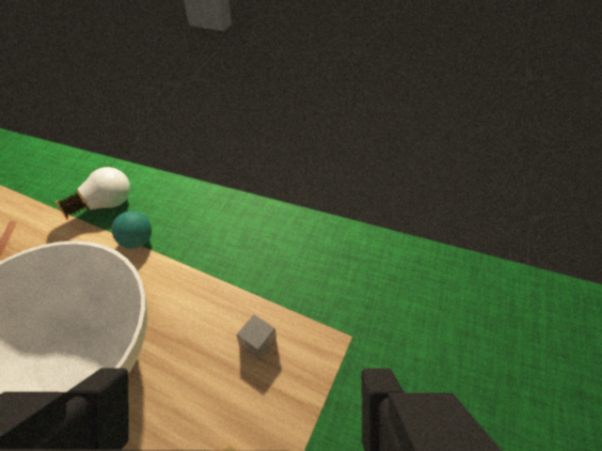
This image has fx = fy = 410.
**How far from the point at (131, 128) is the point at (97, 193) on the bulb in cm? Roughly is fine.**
177 centimeters

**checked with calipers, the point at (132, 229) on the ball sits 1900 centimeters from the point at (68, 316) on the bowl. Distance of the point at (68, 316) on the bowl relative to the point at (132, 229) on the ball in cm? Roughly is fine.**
It looks closer to 10 centimeters, so I'd double-check that 1900 centimeters.

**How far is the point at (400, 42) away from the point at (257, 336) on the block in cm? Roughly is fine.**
268 centimeters

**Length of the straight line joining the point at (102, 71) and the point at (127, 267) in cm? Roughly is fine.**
246 centimeters

